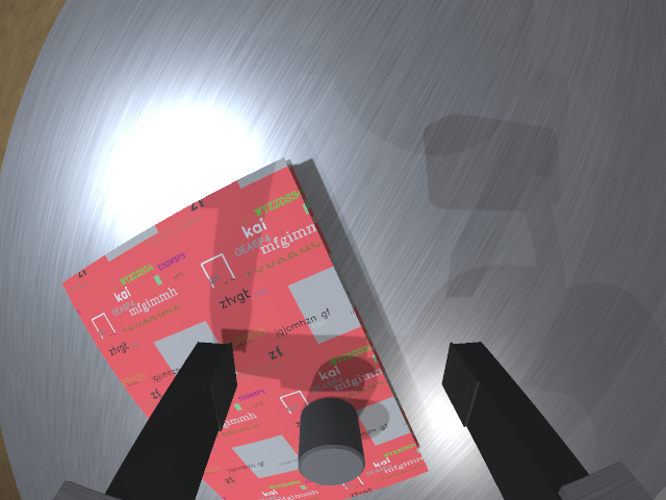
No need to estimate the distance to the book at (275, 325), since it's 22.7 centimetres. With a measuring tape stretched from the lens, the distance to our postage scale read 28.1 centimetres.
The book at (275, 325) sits 22.7 centimetres from the camera.
